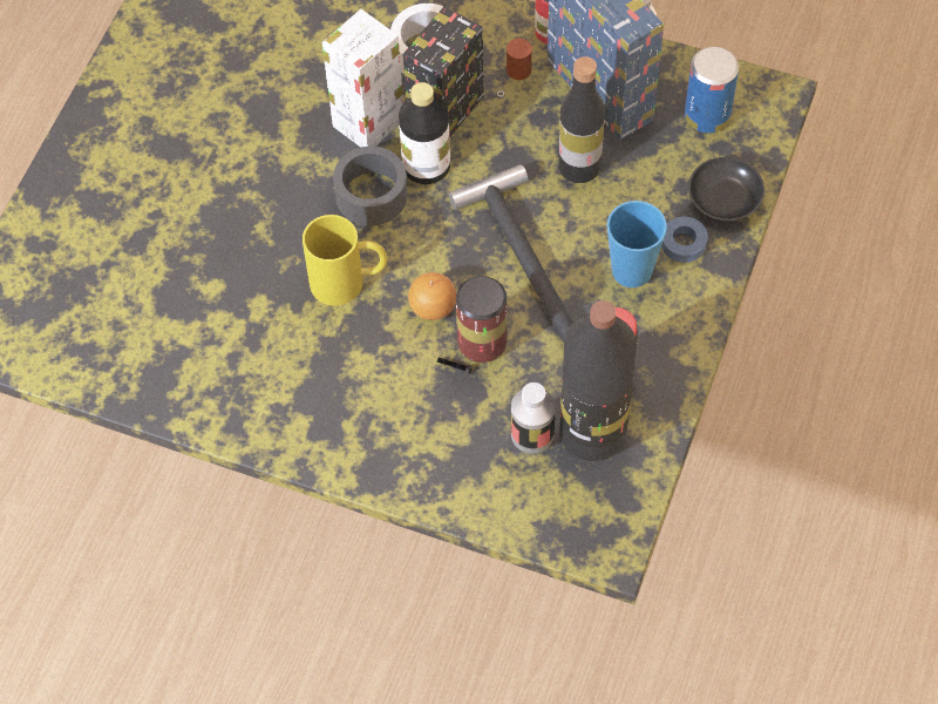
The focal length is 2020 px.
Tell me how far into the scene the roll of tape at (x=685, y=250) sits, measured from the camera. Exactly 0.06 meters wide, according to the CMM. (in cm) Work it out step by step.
Real span: about 6.0 cm (from the question)
Endpoints: (665, 235), (706, 244)
Span in pixels = sqrt((706 - 665)^2 + (244 - 235)^2) = 42 px
Depth = focal length * real span / span in pixels = 2020 * 6.0 / 42 = 288.6 cm
